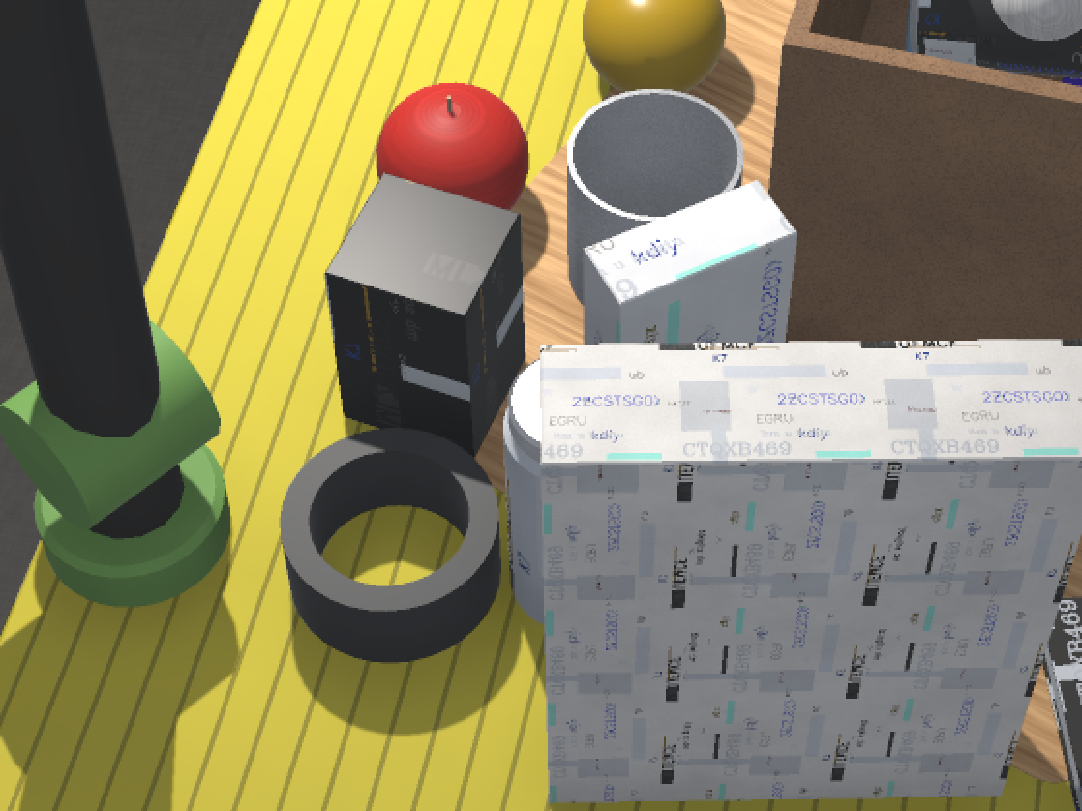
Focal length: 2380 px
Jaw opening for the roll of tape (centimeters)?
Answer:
10 cm
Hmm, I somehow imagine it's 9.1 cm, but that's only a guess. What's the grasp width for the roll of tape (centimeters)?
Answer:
10 cm
